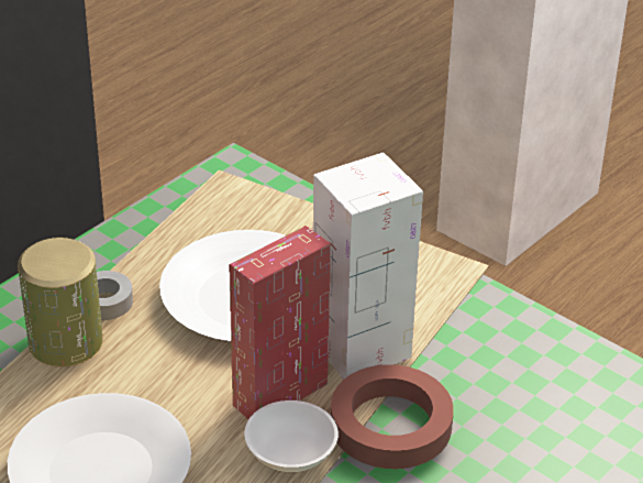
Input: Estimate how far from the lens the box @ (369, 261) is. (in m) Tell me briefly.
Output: I'd estimate 1.42 meters.
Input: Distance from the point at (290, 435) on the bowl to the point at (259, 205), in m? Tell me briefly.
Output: Looks like 0.37 meters.
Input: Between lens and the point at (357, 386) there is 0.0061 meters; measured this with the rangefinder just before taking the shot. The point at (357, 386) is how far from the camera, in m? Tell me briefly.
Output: It looks closer to 1.47 meters, so I'd double-check that 0.0061 meters.
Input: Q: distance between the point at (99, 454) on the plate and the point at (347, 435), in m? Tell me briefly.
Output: That's roughly 0.23 meters.
